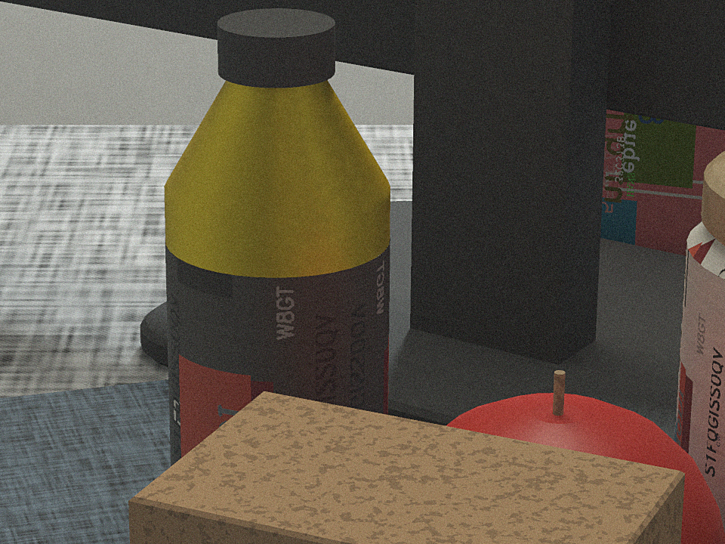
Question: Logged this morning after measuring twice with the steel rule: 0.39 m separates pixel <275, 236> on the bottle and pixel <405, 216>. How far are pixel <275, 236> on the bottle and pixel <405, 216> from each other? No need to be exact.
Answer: 0.39 m.

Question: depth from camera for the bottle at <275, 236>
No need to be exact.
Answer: 0.77 m.

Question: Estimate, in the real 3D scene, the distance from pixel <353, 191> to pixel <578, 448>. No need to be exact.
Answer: 0.14 m.

